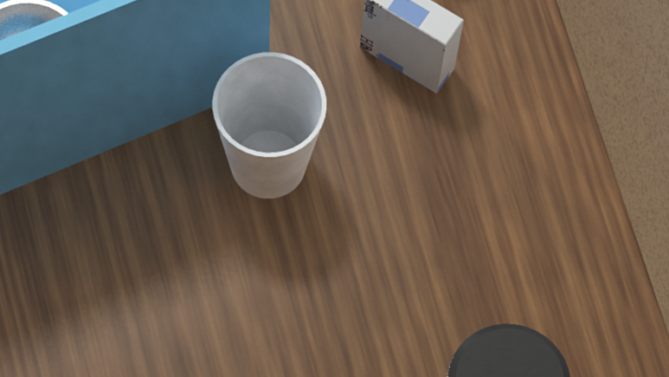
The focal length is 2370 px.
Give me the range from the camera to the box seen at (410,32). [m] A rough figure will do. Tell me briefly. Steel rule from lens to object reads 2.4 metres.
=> The box seen at (410,32) has a depth from the camera of 2.4 metres.
